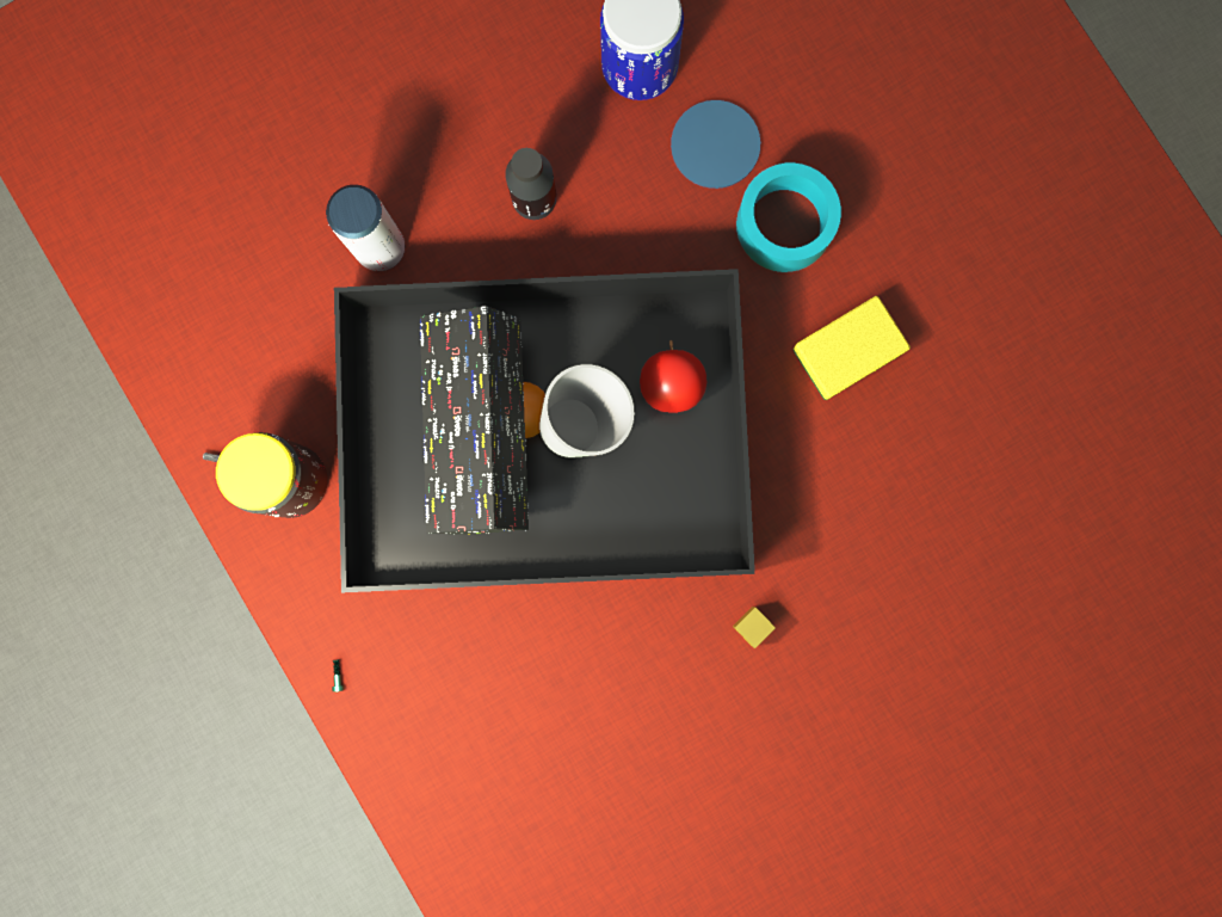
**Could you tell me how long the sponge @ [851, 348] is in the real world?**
4 in

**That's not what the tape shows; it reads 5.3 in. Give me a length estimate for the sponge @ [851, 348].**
5.3 in

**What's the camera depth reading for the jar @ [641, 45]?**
60.7 in

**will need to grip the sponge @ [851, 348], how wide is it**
3.3 in

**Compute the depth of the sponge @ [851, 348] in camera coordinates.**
64.5 in

